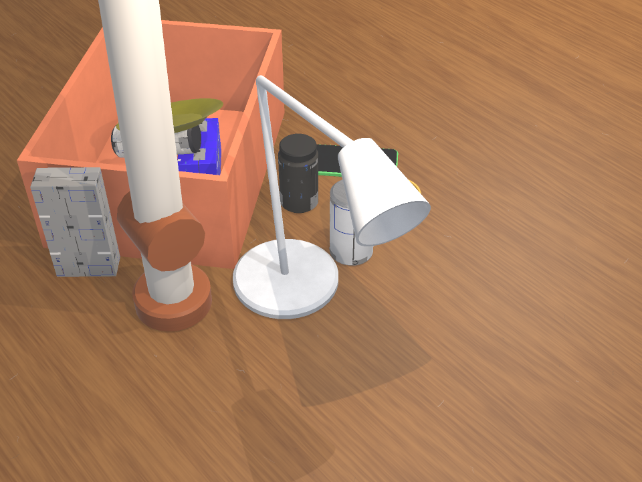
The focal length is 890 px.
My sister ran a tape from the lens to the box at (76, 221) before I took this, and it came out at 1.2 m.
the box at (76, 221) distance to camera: 1.2 m.
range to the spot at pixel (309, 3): 1.841 m.
